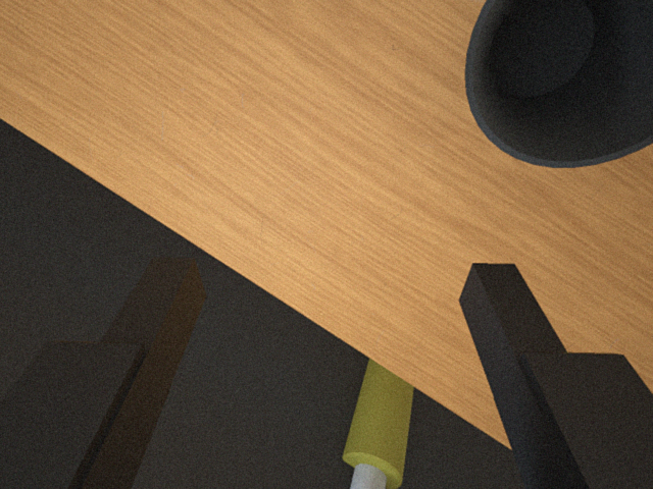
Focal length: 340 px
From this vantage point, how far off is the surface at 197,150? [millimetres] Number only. 330
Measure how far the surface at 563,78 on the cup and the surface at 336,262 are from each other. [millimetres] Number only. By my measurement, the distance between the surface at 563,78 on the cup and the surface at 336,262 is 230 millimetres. 230
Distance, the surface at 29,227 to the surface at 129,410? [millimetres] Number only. 620
